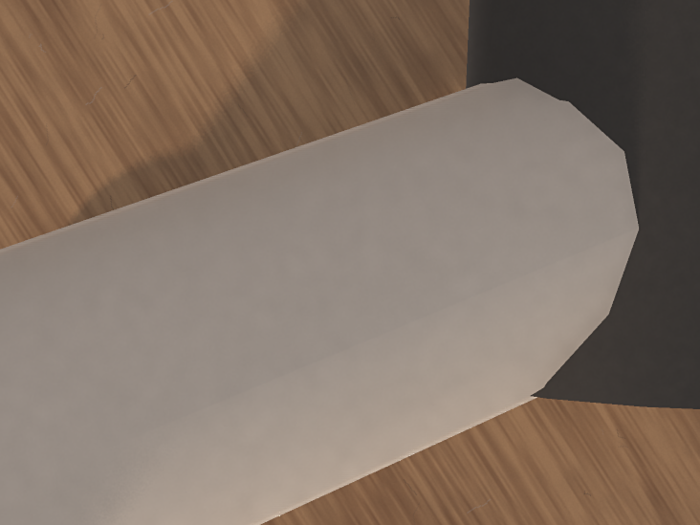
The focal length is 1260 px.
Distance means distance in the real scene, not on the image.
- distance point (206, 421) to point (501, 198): 76mm
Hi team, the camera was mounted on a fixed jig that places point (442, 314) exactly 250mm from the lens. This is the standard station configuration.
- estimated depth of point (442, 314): 250mm
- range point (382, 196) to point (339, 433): 48mm
